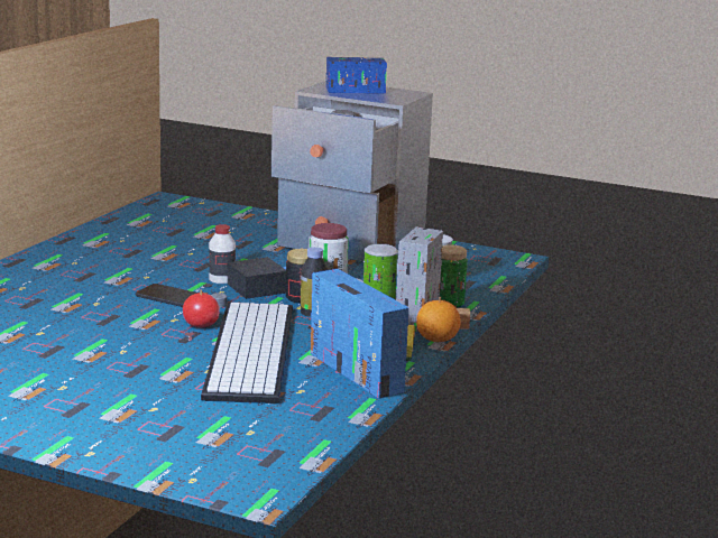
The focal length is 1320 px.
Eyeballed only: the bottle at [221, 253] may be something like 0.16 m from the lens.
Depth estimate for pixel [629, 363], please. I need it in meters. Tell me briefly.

In camera coordinates, pixel [629, 363] has a depth of 4.67 m.

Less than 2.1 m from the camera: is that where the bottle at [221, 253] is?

no

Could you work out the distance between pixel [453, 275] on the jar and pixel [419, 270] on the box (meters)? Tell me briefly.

The distance from pixel [453, 275] on the jar to pixel [419, 270] on the box is 0.16 m.

